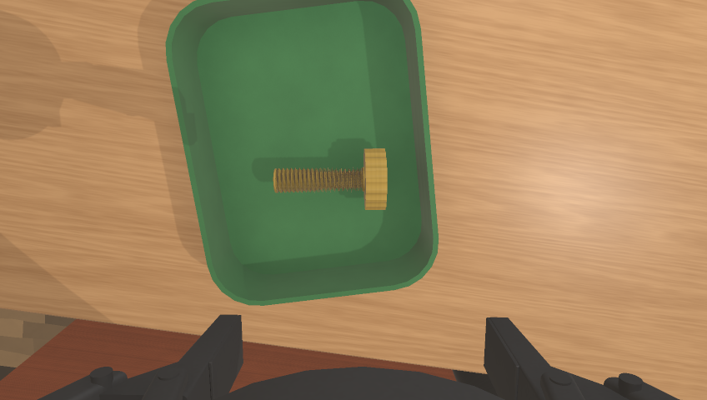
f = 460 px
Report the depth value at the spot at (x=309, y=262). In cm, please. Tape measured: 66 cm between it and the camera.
66 cm
